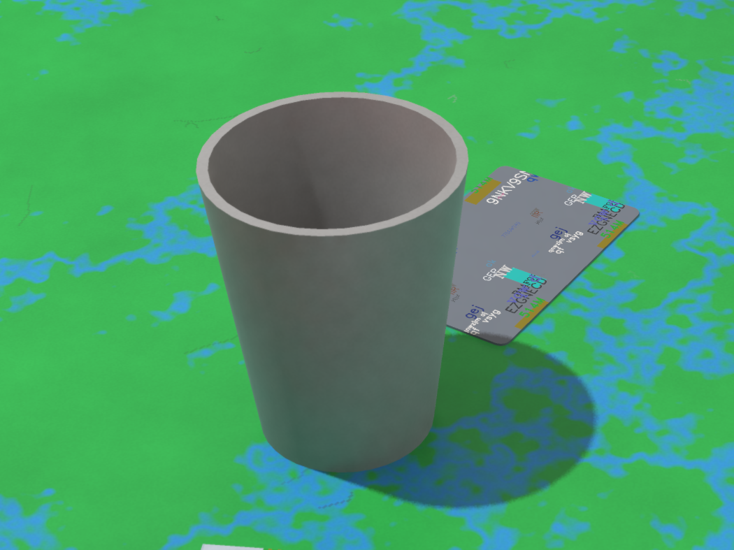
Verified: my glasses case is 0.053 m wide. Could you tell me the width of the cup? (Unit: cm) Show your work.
Distance from the camera ≈ 49.6 cm
Edges: (231, 308), (456, 250)
Size in the image = √((456 - 231)² + (308 - 250)²) = 232 px
Focal length ≈ 1910 px
Actual size = distance from the camera × size in the image / focal length = 49.6 × 232 / 1910 = 6.0 cm
